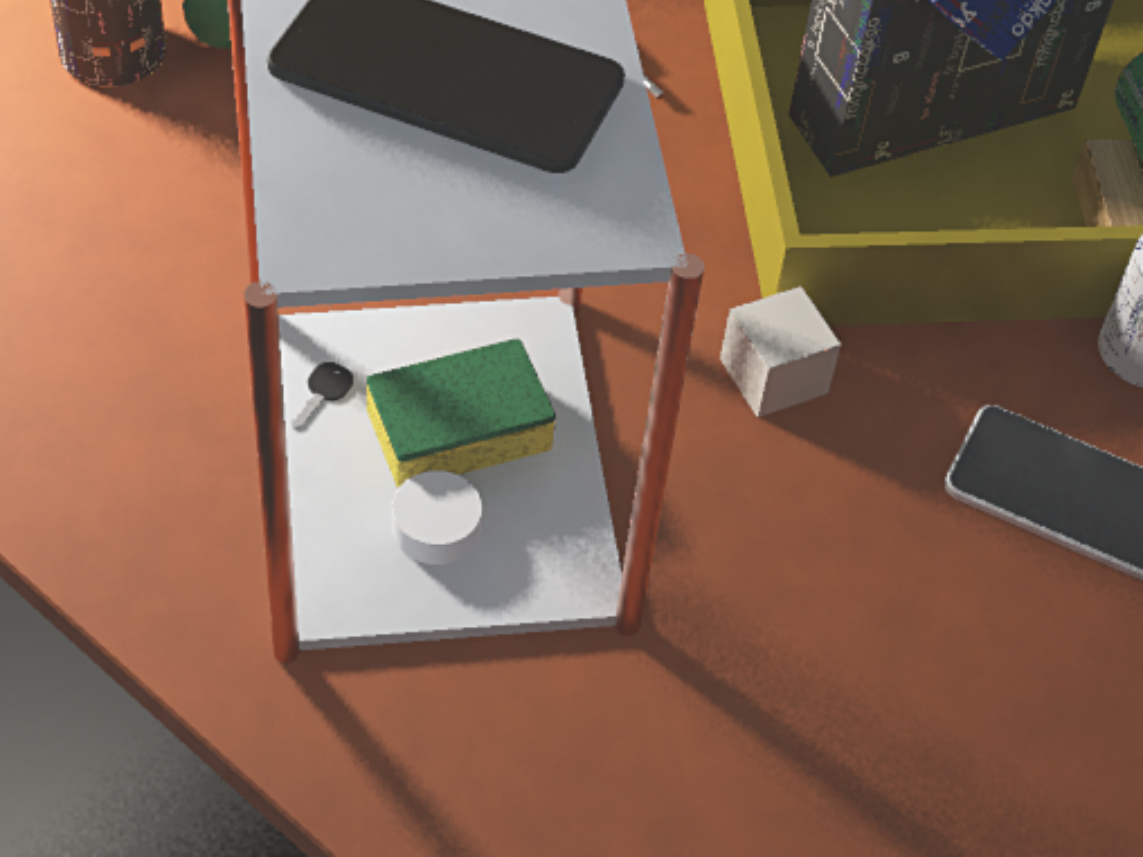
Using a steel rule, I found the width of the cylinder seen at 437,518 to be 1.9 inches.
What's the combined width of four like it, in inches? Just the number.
7.6

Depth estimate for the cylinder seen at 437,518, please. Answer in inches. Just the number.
45.6

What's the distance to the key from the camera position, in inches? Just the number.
48.7

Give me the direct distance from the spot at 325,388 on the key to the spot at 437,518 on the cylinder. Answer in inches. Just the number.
4.9

